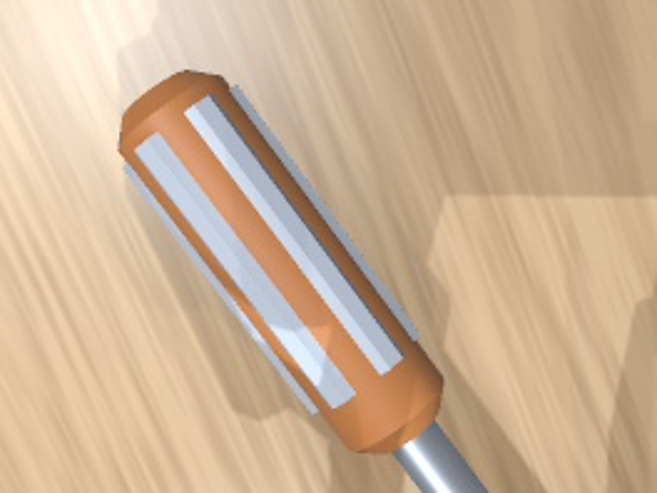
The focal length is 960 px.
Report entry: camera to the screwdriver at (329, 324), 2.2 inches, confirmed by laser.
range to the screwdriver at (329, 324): 2.2 inches.
